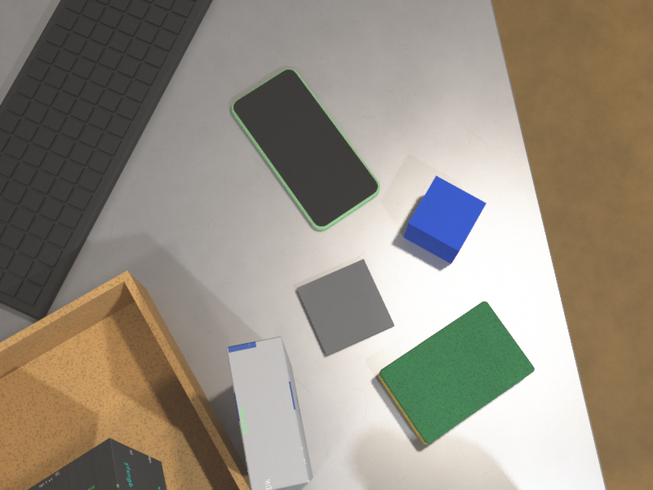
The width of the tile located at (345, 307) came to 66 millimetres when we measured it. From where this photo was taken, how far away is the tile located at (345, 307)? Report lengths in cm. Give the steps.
True size: about 6.6 cm, as given
Opposite edges: (311, 322), (379, 292)
Apparent size = sqrt((379 - 311)^2 + (322 - 292)^2) = 74 px
Focal length: about 890 px
Depth = focal length * true size / apparent size = 890 * 6.6 / 74 = 79.4 cm
